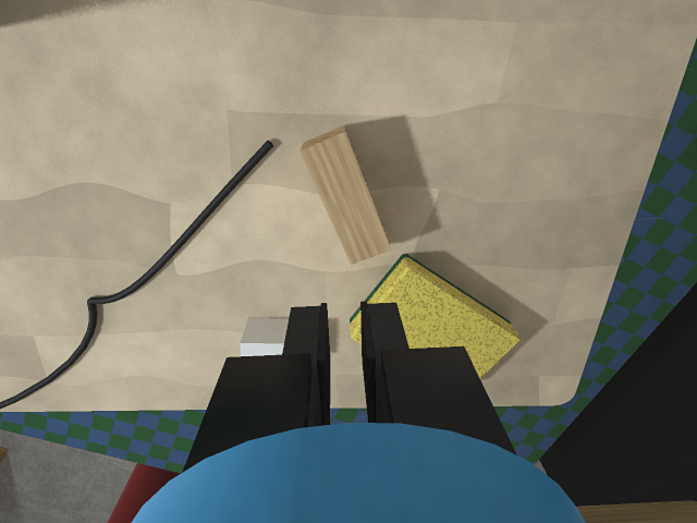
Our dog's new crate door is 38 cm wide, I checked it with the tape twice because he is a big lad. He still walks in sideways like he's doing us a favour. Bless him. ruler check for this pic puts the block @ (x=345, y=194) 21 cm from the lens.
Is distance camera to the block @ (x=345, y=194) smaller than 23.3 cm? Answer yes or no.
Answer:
yes
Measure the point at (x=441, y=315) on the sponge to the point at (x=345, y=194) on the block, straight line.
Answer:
10 cm
